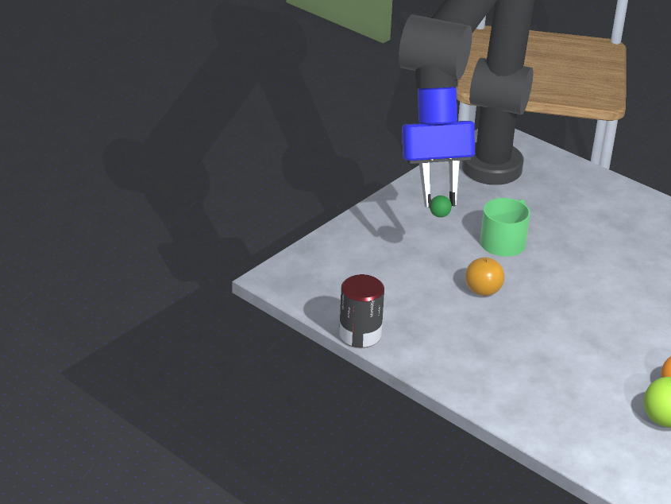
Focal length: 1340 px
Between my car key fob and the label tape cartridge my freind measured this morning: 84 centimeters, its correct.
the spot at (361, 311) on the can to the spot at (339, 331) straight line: 9 centimeters
